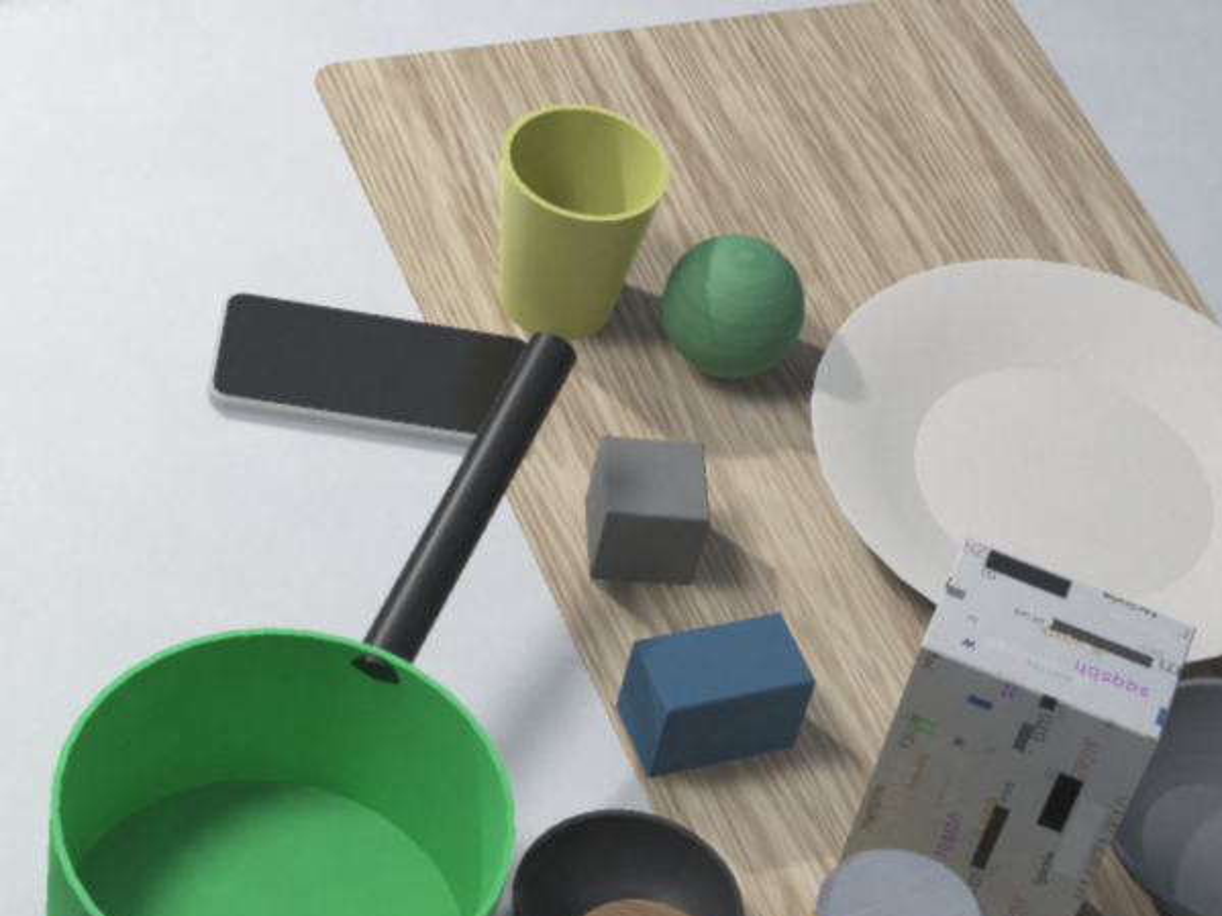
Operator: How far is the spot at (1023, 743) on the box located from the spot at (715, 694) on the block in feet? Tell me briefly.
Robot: Looks like 0.5 ft.
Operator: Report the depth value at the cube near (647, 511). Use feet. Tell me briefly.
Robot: 4.7 ft.
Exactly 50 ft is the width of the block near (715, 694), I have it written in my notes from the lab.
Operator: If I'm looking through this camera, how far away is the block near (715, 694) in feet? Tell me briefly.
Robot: Looks like 4.5 ft.
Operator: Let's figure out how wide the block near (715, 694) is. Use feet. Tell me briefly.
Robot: That 50 ft doesn't fit this picture. I'd estimate 0.2 ft.
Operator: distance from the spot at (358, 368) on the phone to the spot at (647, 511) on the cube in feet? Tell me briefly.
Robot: Roughly 0.5 ft.
